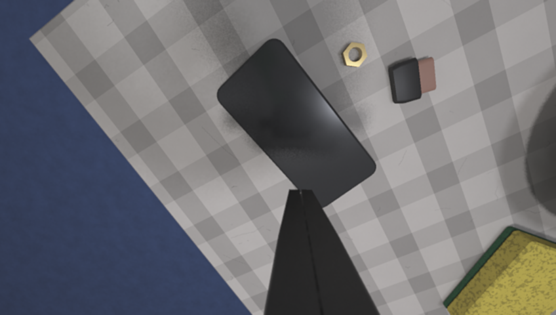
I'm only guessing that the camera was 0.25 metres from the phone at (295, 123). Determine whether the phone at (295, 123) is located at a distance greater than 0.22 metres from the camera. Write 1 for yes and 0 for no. 0
